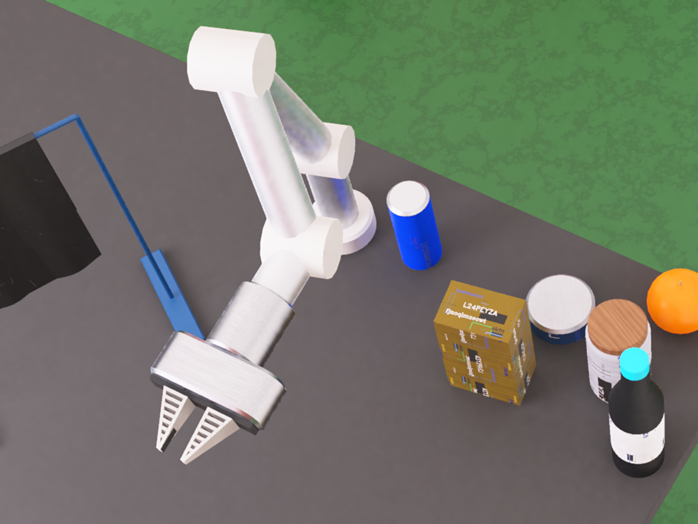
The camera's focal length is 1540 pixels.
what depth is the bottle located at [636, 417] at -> That's 1.66 m.
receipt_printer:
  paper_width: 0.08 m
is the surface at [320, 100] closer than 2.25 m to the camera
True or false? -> False.
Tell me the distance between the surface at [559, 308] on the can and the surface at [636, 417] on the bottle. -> 0.25 m or so.
